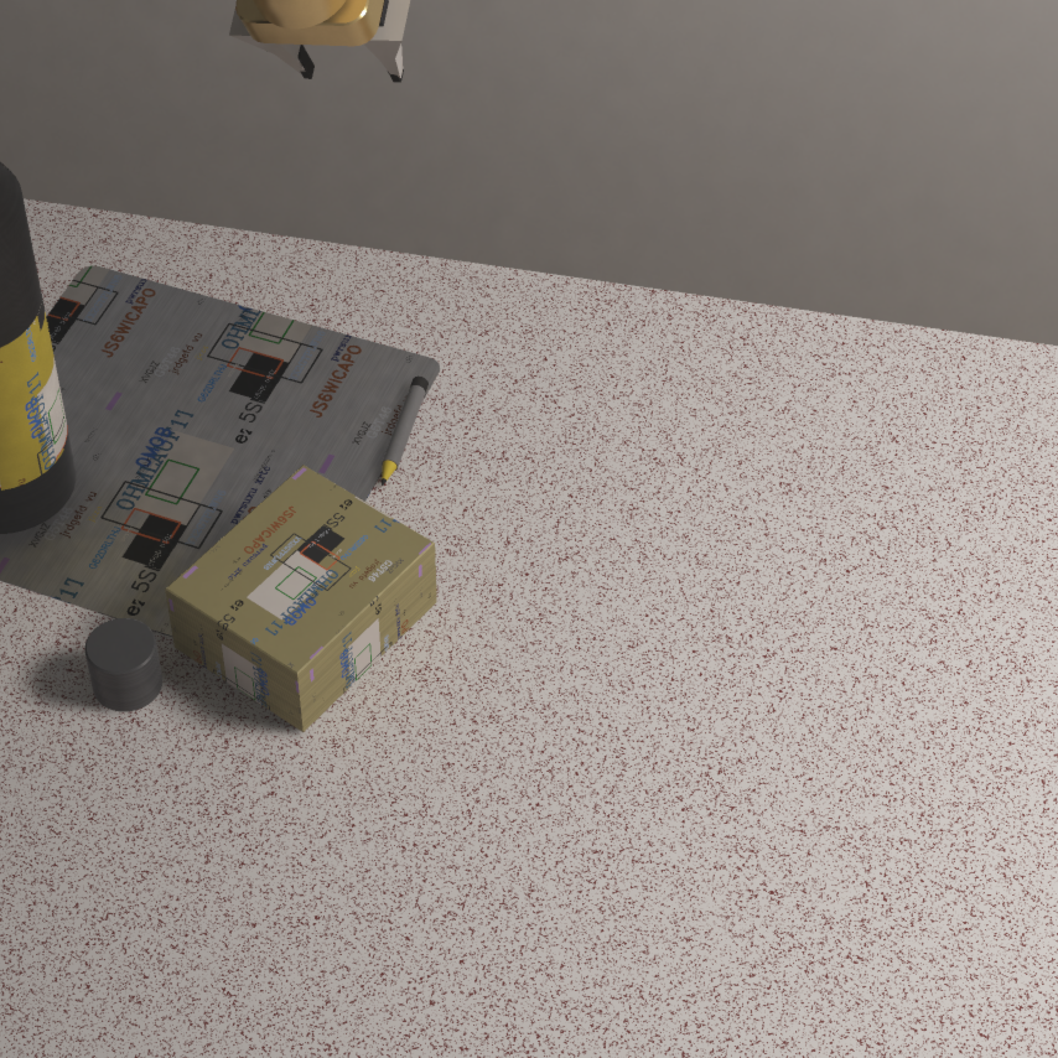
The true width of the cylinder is 0.04 m.
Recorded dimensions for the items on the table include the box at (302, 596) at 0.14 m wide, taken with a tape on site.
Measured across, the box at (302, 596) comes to 0.14 m.
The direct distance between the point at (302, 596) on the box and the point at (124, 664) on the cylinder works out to 0.11 m.
